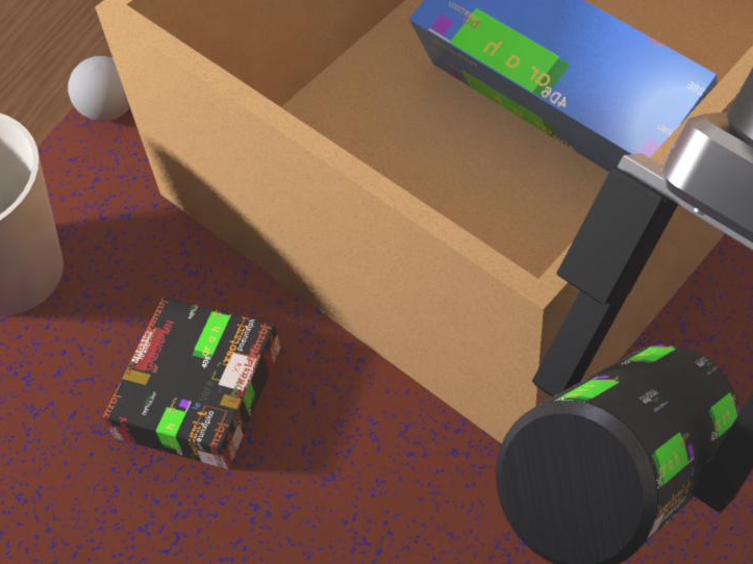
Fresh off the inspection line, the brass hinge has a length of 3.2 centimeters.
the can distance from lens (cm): 46.9
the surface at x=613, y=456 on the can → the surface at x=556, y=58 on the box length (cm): 37.4
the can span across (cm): 6.4
